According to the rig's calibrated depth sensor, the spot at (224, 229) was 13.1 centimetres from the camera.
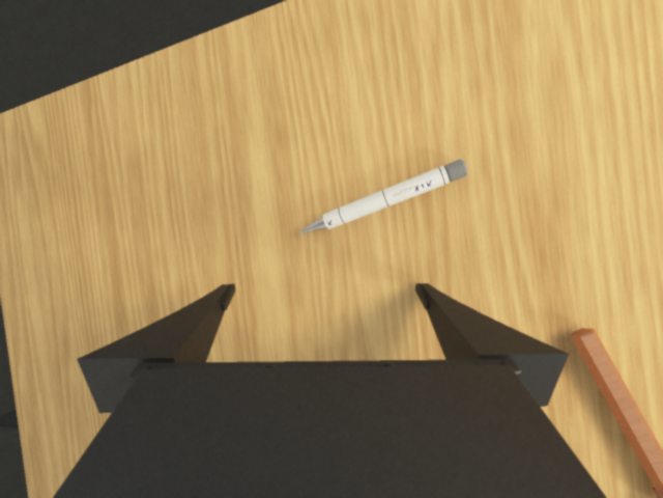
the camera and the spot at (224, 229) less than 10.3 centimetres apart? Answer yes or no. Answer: No.
